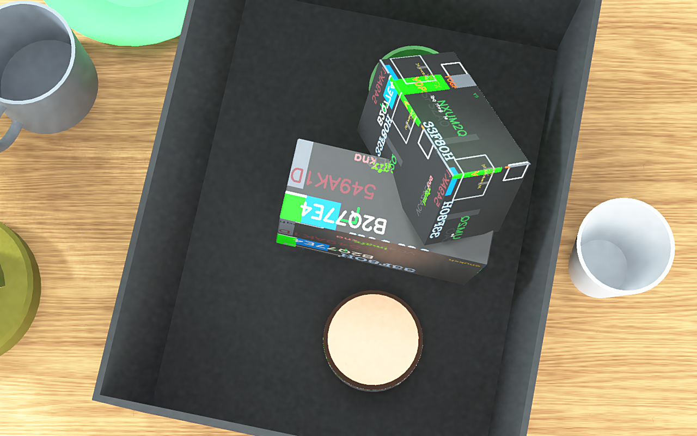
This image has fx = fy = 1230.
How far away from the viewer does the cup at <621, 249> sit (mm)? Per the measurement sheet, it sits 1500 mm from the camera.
1500 mm

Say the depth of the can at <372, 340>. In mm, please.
~1435 mm

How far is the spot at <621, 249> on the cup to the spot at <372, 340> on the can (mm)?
~329 mm

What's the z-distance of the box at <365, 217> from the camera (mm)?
~1291 mm

